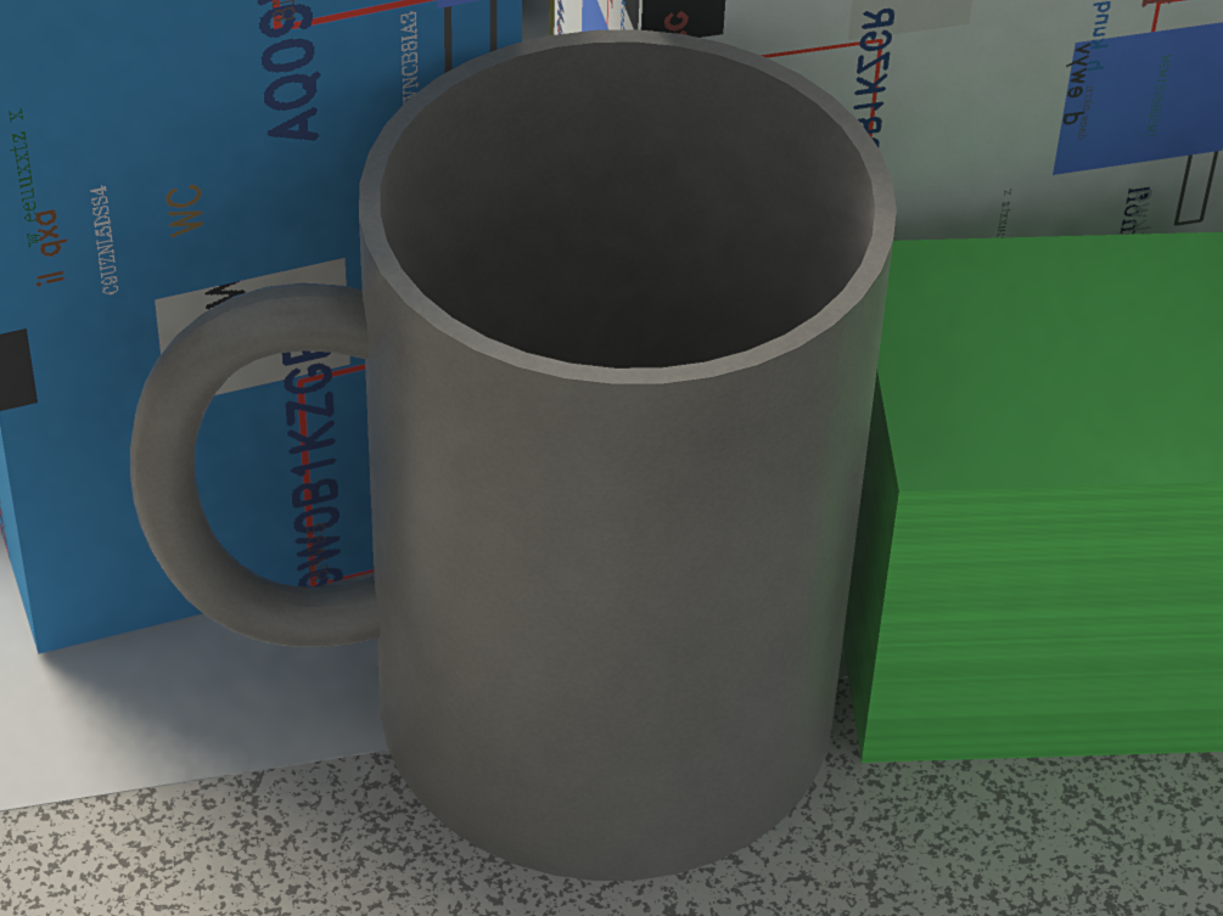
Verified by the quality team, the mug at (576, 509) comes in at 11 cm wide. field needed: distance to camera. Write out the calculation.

True size ≈ 11.0 cm (your figure)
Endpoints: (141, 395), (862, 485)
Size in the image = √((862 - 141)² + (485 - 395)²) = 727 px
Focal length ≈ 3060 px
Distance from the camera = focal length · true size / size in the image = 3060 · 11.0 / 727 = 46.3 cm
